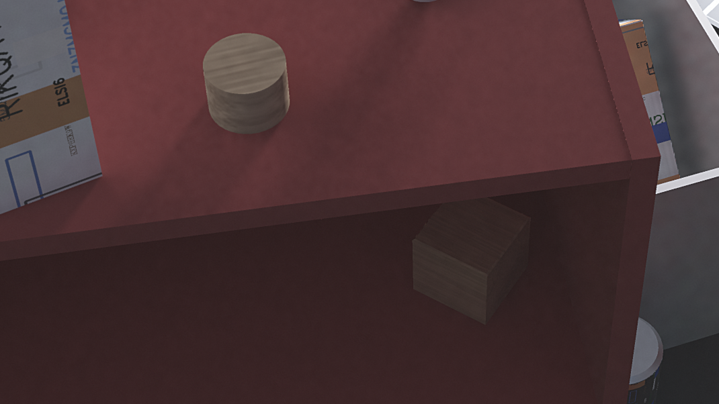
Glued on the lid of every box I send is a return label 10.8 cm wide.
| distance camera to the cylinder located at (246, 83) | 83.7 cm |
